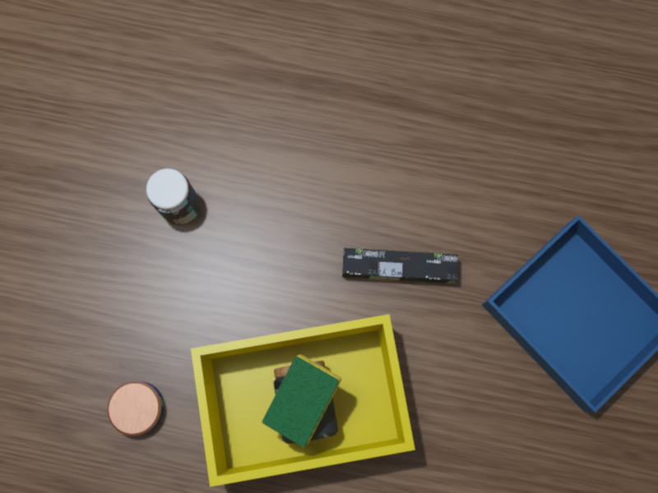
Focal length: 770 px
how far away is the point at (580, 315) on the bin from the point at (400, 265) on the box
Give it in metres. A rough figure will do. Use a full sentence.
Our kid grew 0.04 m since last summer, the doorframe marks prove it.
From the point at (400, 265) on the box to the point at (580, 315) on the bin it is 0.31 m.
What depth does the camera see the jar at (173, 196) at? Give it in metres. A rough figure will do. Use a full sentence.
The depth at the jar at (173, 196) is 1.19 m.
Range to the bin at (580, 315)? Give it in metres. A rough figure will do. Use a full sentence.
Along the camera's viewing axis, the bin at (580, 315) is 1.28 m out.
